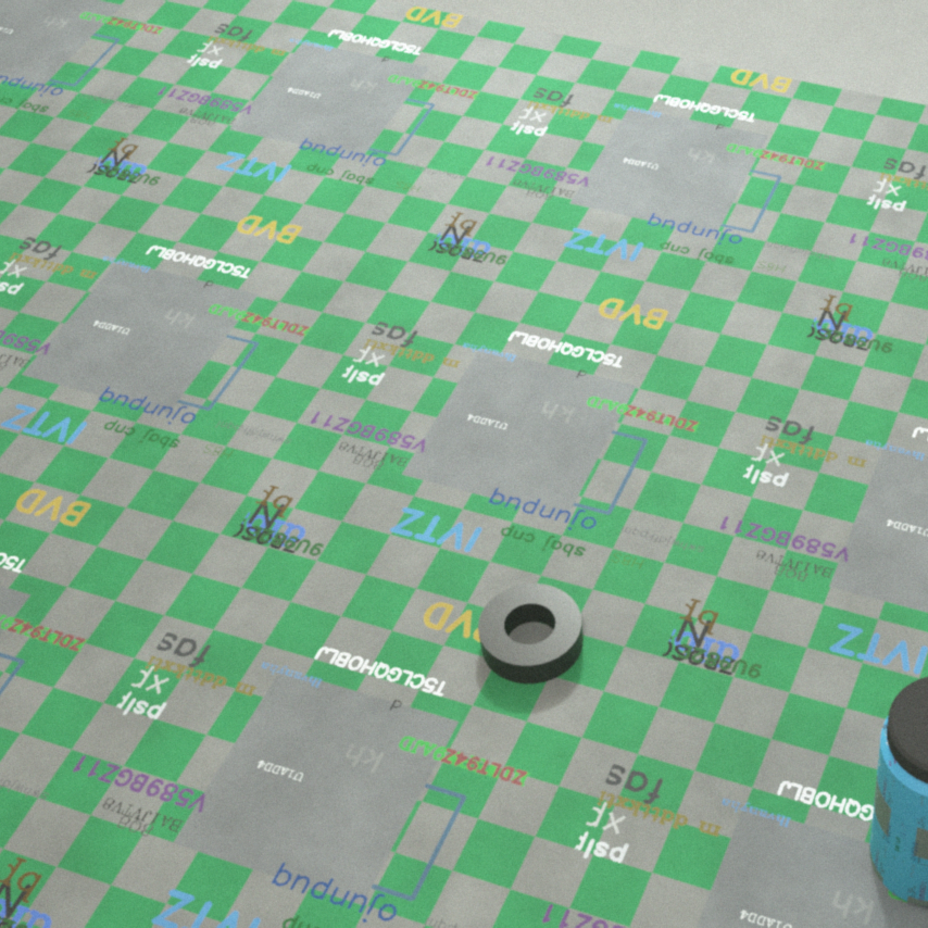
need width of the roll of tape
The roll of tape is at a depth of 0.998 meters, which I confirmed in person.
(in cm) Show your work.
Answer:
Distance ≈ 99.8 cm, as given
Endpoints: (479, 633), (581, 633)
Size in pixels = 581 - 479 = 102 px
Focal length ≈ 1840 px
True size = distance * size in pixels / focal length = 99.8 * 102 / 1840 = 5.5 cm
